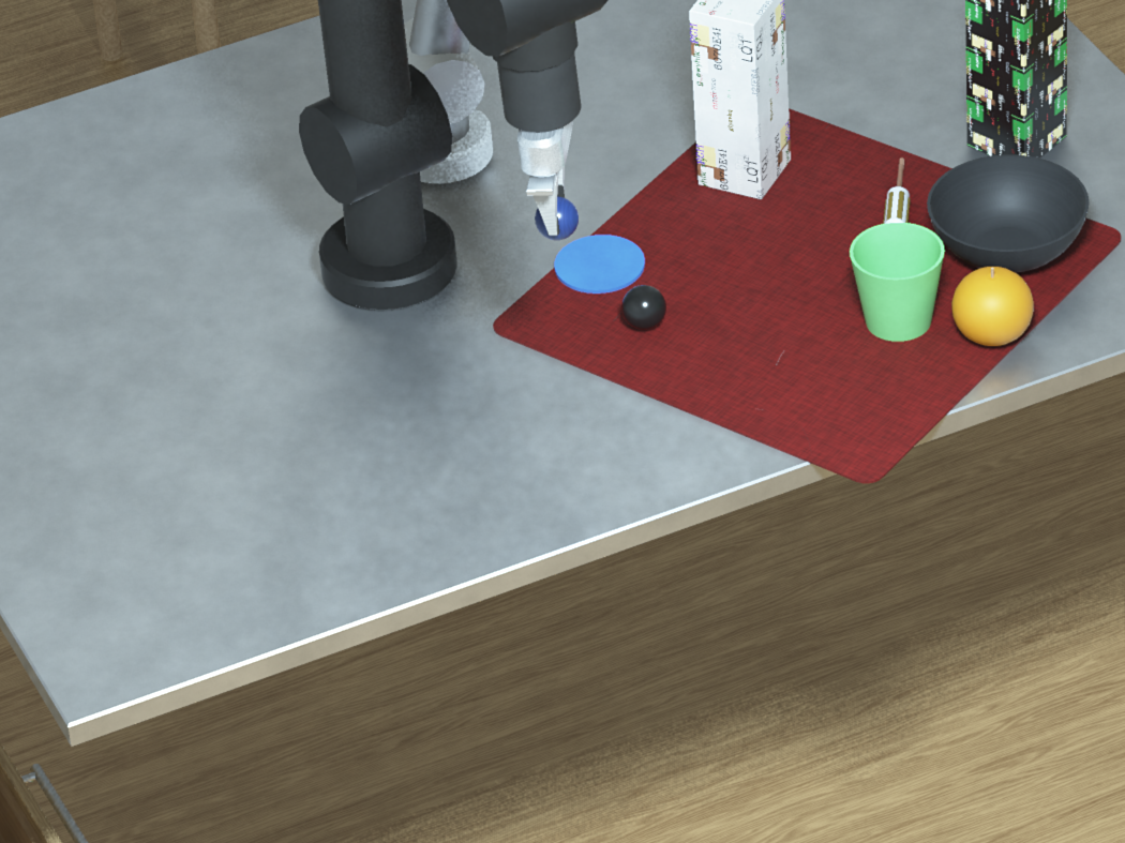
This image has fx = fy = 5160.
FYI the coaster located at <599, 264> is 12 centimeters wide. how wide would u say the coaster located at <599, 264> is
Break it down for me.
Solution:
True size ≈ 12.0 cm (your figure)
There's nothing to calculate: the width is 12.0 cm.
